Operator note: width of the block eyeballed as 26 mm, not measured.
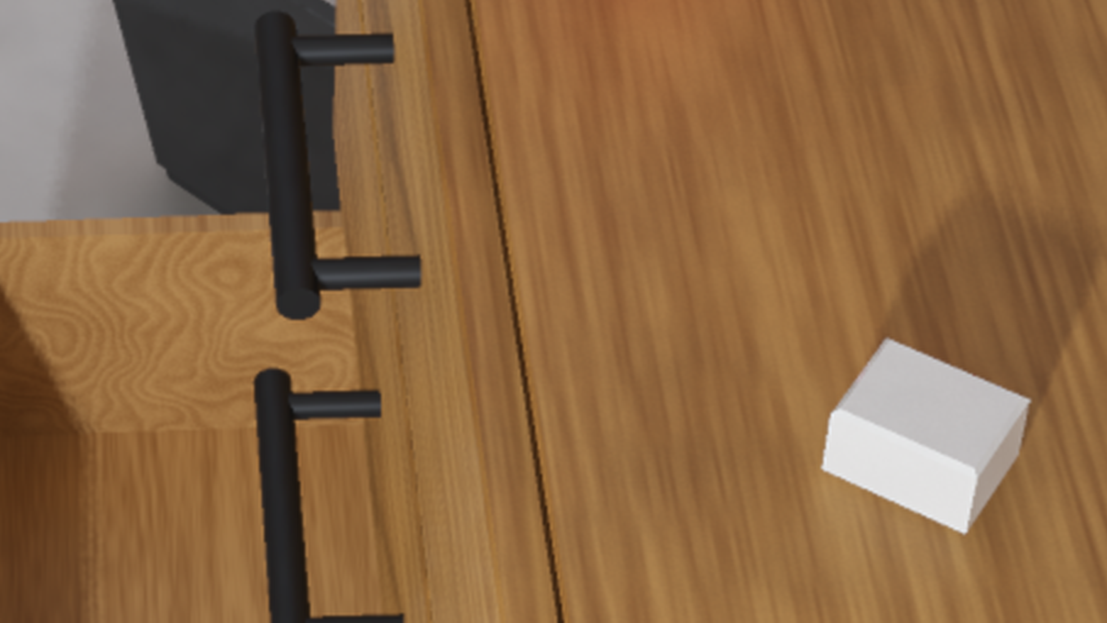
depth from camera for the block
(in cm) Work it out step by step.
Actual size ≈ 3.3 cm
Endpoints: (844, 397), (1005, 470)
Apparent size = √((1005 - 844)² + (470 - 397)²) = 177 px
Focal length ≈ 3530 px
Depth = focal length · actual size / apparent size = 3530 · 3.3 / 177 = 65.8 cm
